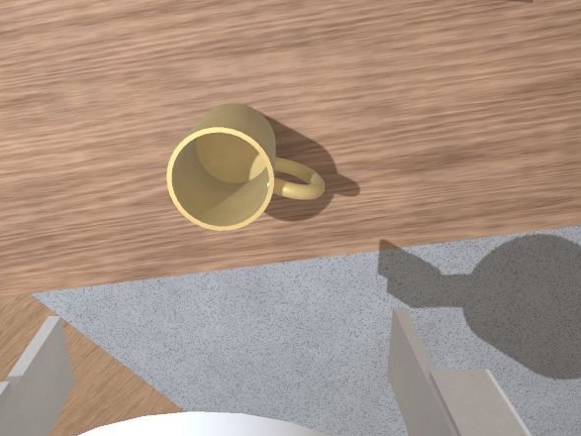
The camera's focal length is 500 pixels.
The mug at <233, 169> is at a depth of 393 mm.
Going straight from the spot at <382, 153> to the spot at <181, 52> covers 171 mm.
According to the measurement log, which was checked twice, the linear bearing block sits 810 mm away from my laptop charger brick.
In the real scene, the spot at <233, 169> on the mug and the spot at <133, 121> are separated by 86 mm, point to point.
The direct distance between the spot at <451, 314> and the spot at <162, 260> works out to 259 mm.
